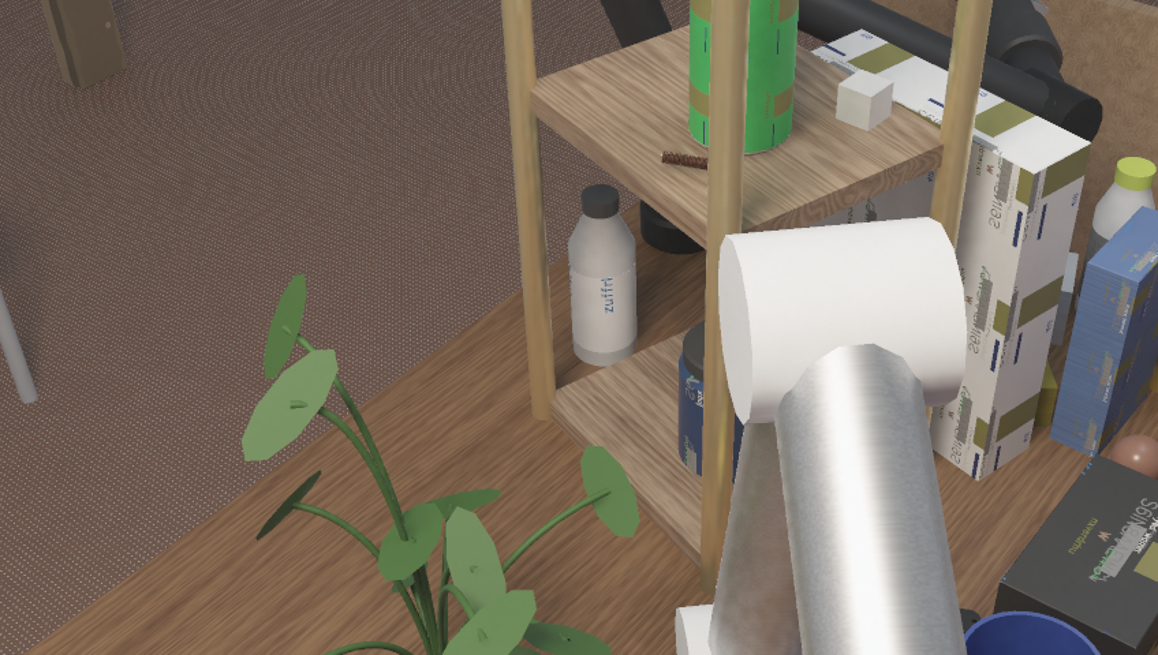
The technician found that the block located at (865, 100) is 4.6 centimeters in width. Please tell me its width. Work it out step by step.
Physical size ≈ 4.6 cm (from the question)
There's nothing to calculate: the width is 4.6 cm.
